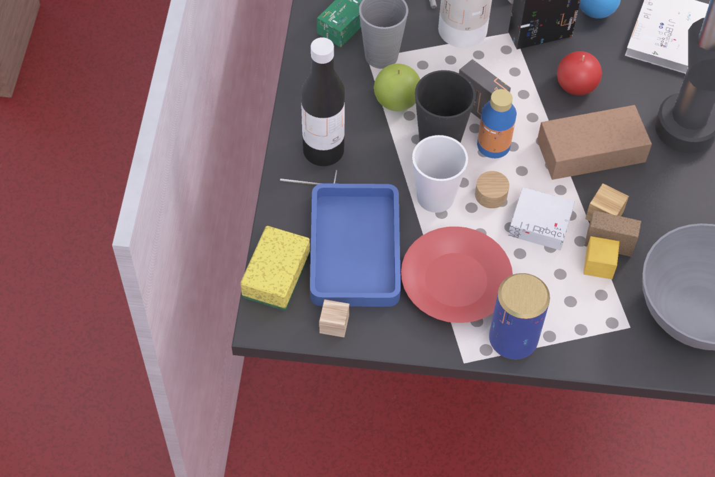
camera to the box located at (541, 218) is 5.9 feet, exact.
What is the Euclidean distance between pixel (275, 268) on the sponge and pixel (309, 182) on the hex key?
0.6 feet.

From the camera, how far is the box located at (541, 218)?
5.9 feet.

